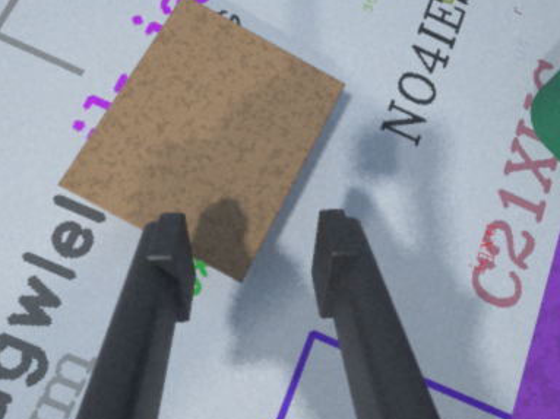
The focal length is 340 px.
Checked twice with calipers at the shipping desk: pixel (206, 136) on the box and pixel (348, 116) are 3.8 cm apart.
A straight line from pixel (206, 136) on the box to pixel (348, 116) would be 3.8 cm long.
